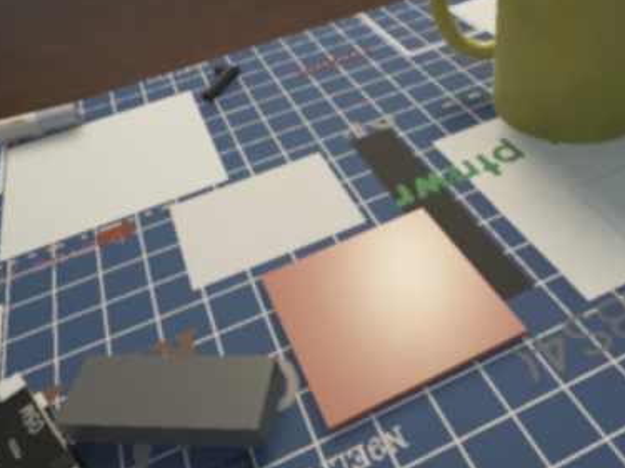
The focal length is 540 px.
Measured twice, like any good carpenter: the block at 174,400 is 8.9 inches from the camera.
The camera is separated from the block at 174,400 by 8.9 inches.
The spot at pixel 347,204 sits 12.6 inches from the camera.
